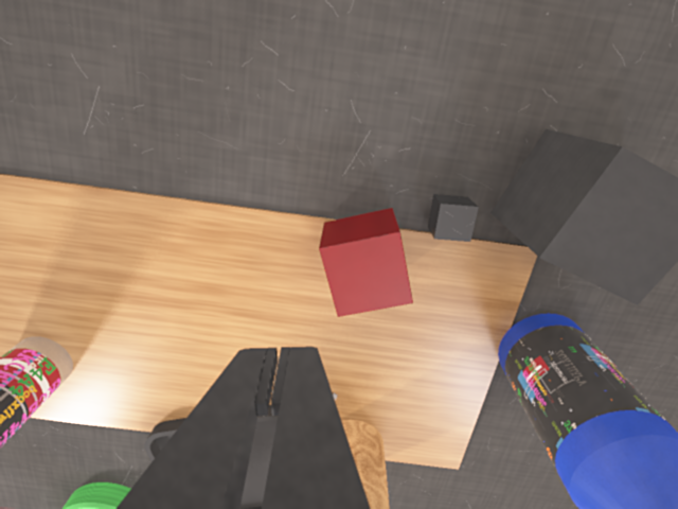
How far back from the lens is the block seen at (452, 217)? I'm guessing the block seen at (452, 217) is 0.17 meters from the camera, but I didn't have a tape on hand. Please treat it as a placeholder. 0.24 meters
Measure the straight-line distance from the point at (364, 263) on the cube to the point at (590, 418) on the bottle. 0.14 meters
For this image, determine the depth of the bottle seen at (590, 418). 0.2 meters
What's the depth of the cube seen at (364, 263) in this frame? 0.22 meters
